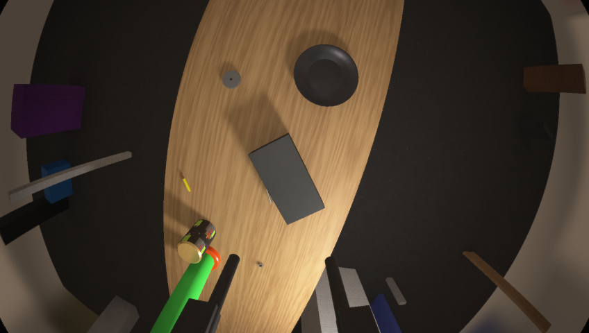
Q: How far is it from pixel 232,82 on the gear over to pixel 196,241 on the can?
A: The distance from pixel 232,82 on the gear to pixel 196,241 on the can is 377 mm.
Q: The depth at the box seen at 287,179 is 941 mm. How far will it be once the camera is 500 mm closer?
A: Going by the figure you gave, it's 441 mm.
